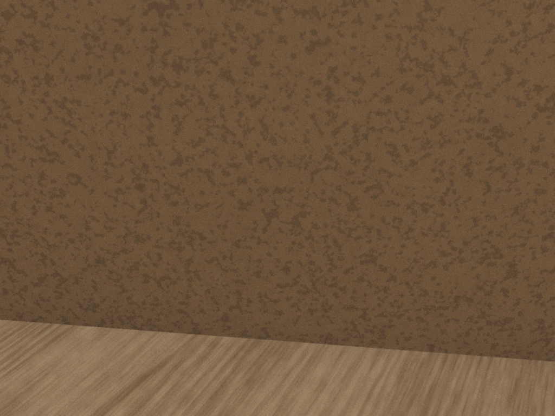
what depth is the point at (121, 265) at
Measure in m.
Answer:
0.197 m
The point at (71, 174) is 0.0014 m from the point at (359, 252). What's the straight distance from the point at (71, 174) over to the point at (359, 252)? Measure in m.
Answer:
That 0.0014 m doesn't fit this picture. I'd estimate 0.097 m.
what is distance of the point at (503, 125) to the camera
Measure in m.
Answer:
0.165 m
